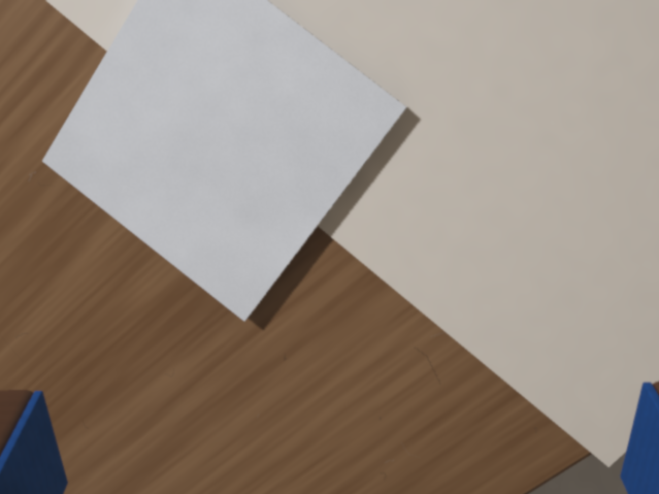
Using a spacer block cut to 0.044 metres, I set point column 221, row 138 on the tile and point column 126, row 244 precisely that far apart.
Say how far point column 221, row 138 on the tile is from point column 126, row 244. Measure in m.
0.044 metres
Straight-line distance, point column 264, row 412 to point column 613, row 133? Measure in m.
0.119 metres
